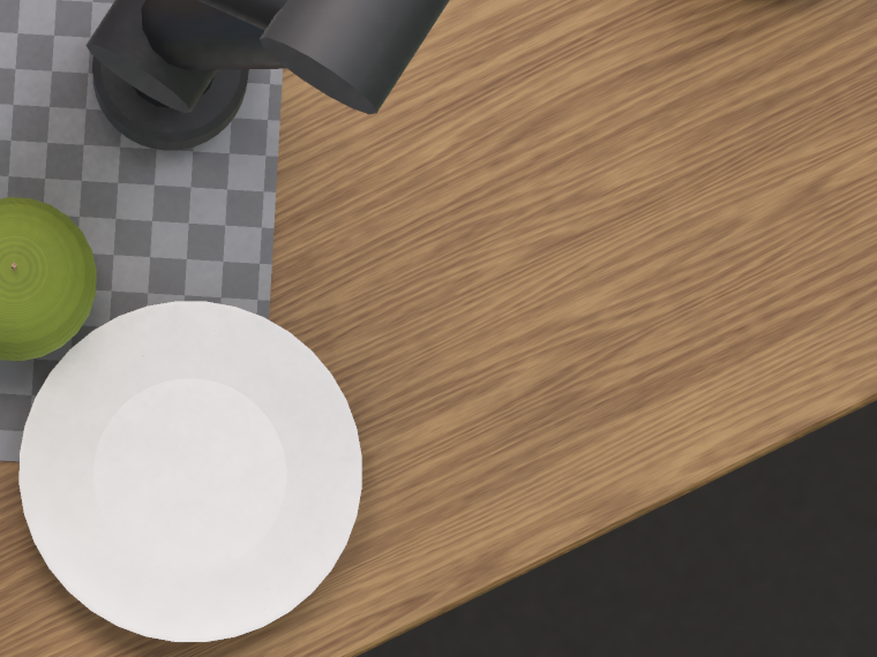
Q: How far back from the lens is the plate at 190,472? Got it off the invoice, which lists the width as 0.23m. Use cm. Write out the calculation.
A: Real size: about 23.0 cm (as stated)
Endpoints: (20, 471), (361, 471)
Apparent size = 361 - 20 = 341 px
Focal length: about 5760 px
Depth = focal length * real size / apparent size = 5760 * 23.0 / 341 = 388.5 cm
